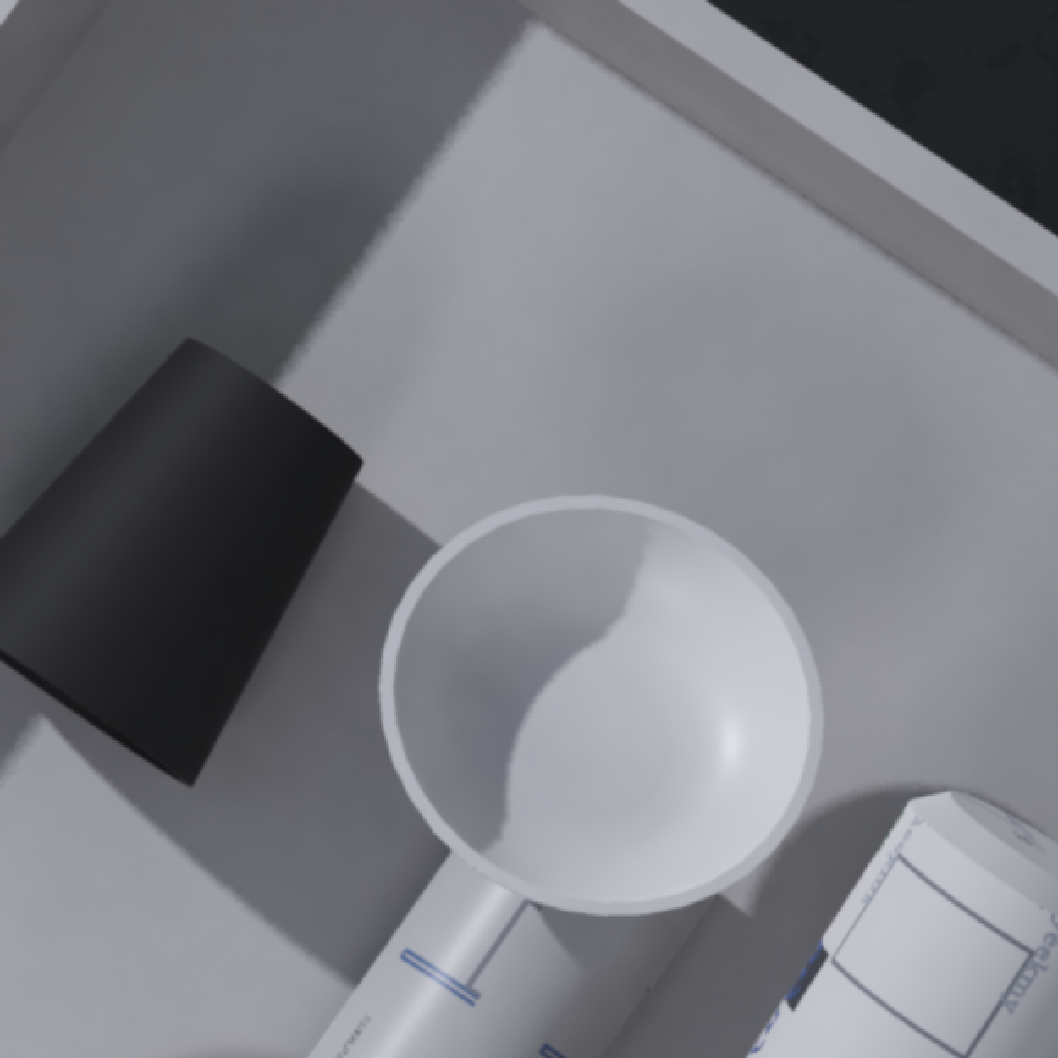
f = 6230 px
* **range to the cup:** 135 centimeters
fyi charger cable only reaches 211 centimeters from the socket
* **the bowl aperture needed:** 10 centimeters
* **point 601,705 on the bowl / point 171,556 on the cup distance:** 10 centimeters
